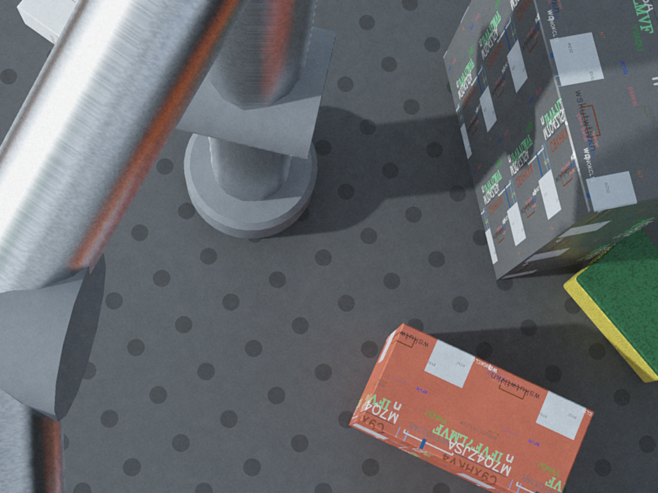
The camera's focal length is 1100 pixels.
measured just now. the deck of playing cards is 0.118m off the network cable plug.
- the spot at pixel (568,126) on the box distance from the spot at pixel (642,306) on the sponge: 0.208m
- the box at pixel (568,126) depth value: 0.566m
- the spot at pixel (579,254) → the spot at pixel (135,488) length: 0.325m
